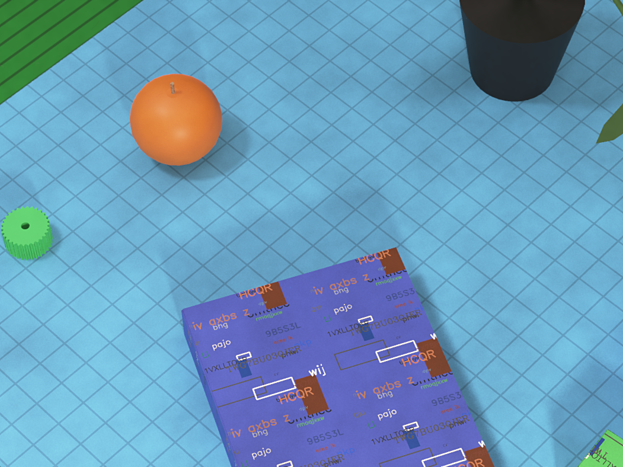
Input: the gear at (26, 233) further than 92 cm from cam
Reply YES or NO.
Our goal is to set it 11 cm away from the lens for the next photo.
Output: YES.
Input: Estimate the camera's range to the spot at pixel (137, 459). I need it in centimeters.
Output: 116 cm, roughly.
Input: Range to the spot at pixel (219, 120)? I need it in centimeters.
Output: Estimated at 127 cm.
